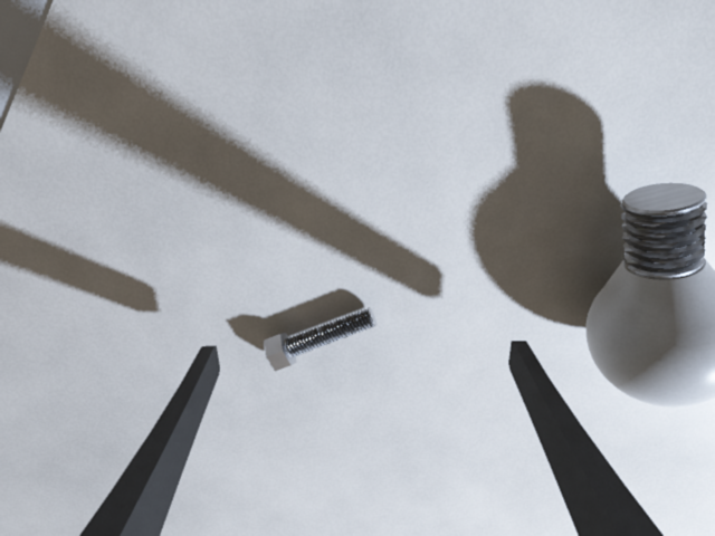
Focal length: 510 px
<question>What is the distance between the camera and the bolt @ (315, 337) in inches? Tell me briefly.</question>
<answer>The bolt @ (315, 337) sits 6 in from the camera.</answer>
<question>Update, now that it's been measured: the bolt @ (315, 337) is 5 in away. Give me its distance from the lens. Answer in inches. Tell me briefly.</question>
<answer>The bolt @ (315, 337) has a depth from the camera of 5 in.</answer>
